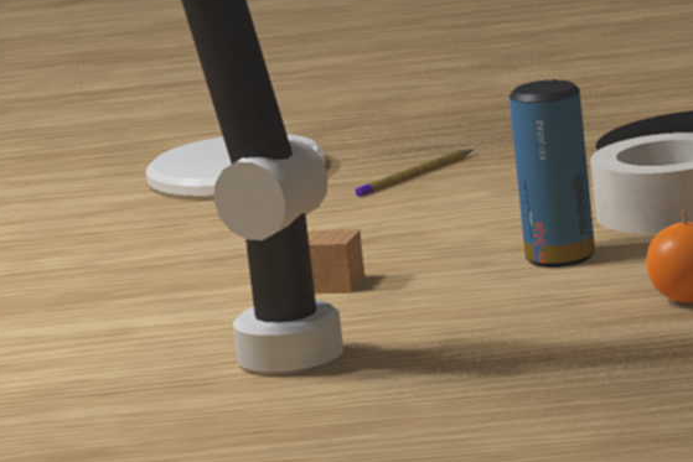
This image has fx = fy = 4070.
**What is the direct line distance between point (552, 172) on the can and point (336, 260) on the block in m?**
About 0.17 m

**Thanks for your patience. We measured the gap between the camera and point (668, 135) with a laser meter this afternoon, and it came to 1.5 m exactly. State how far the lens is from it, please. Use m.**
1.5 m

